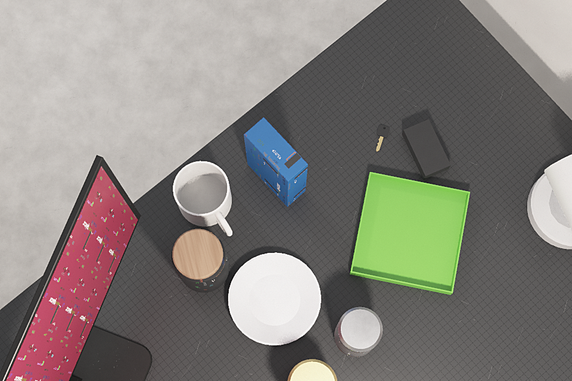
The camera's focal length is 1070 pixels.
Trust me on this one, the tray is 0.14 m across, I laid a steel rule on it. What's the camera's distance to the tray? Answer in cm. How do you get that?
Real span = 14.0 cm (as stated)
Opposite edges: (359, 223), (460, 243)
Apparent span = √((460 - 359)² + (243 - 223)²) = 103 px
Depth = focal length × real span / apparent span = 1070 × 14.0 / 103 = 145.4 cm
